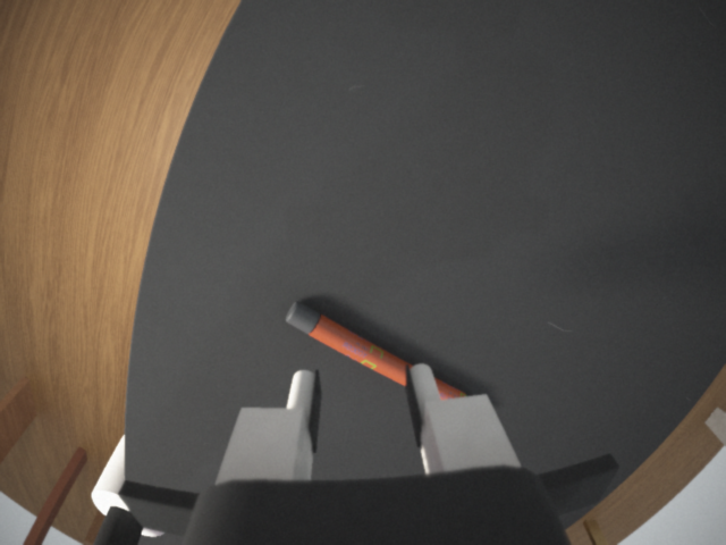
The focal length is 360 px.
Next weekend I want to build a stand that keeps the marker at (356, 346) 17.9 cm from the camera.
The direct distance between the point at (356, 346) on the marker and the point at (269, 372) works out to 6.1 cm.
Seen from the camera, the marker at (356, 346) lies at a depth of 18.9 cm.
